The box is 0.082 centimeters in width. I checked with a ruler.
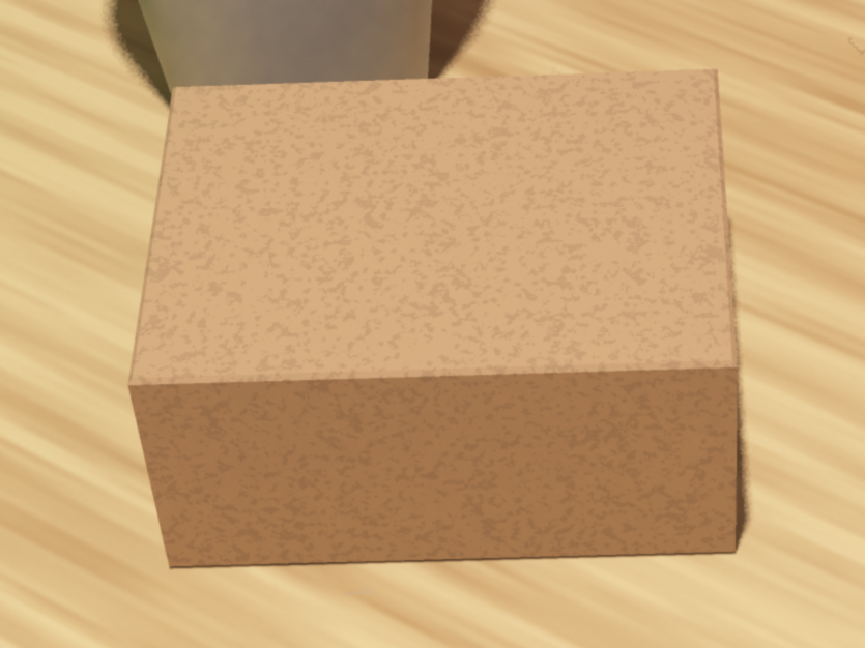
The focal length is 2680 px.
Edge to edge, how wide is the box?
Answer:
I think there's been a mix-up: it looks like 9.6 centimeters, not 0.082 centimeters.
